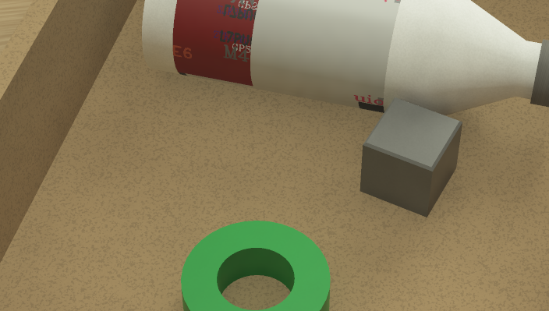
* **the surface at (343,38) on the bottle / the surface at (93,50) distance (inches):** 5
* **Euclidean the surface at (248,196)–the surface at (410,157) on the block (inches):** 3.1
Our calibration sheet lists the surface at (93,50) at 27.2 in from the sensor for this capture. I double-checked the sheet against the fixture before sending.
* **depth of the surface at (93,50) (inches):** 27.2
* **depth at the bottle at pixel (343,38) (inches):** 25.2
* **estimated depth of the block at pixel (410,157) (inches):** 24.3
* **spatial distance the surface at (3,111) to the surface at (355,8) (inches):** 6.9
